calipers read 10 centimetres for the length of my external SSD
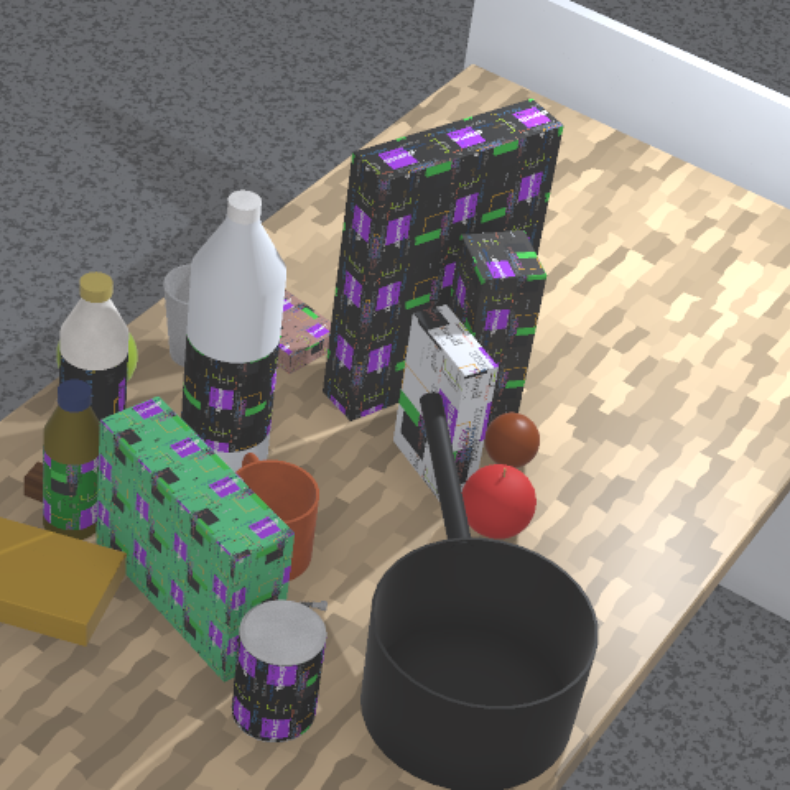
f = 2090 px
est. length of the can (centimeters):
13
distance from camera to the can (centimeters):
176
